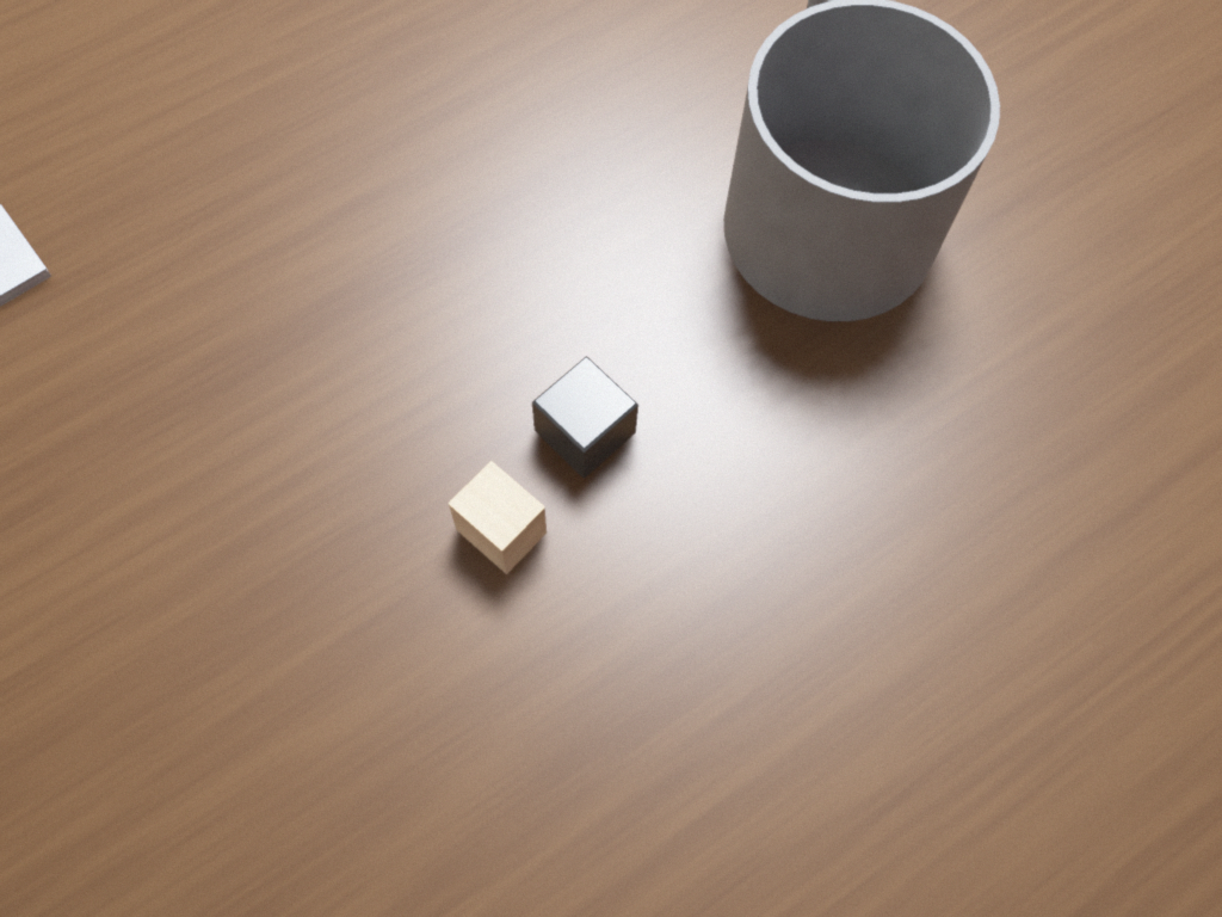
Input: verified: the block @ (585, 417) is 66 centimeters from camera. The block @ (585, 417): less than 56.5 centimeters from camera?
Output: No.
